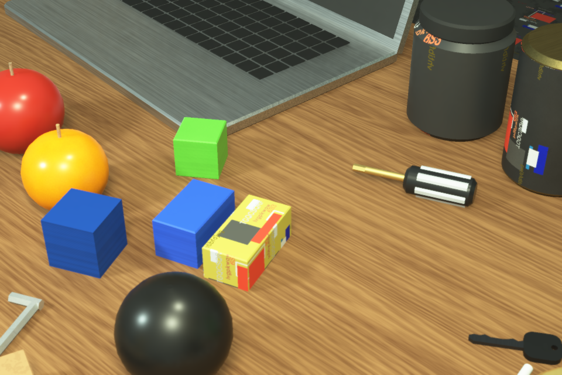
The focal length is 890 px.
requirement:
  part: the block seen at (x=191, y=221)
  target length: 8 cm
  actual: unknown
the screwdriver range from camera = 65 cm
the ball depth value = 47 cm
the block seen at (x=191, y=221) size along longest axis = 6 cm
